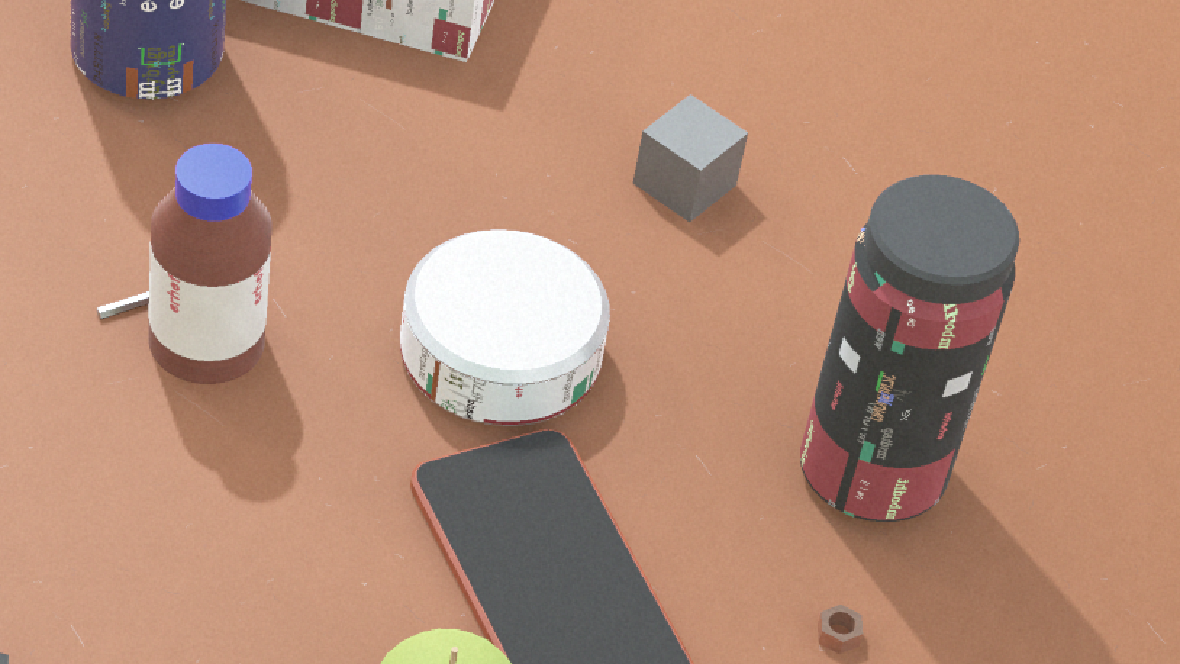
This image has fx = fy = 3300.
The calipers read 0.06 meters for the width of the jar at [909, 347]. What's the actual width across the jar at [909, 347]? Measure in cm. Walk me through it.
Physical span ~ 6.0 cm (from the question)
So the width is 6.0 cm.
